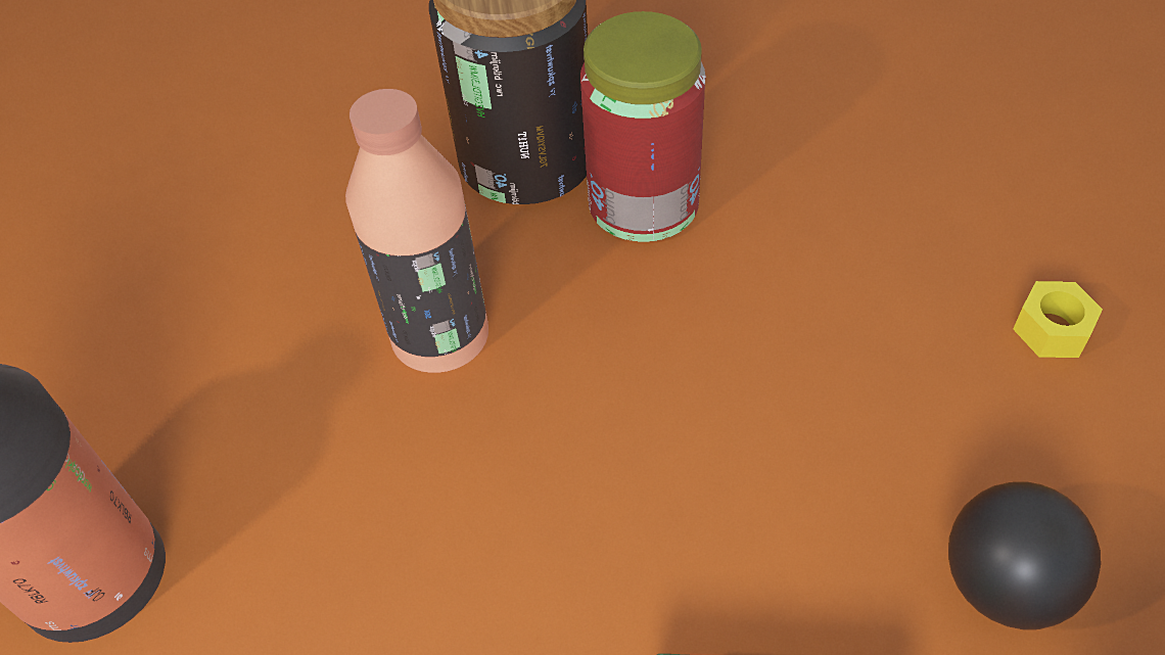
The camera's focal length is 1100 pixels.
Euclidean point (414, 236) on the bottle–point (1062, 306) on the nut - 36.4 cm.
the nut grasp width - 3.8 cm.
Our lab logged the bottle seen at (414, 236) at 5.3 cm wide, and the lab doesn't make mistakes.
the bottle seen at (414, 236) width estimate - 5.3 cm.
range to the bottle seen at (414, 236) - 51.4 cm.
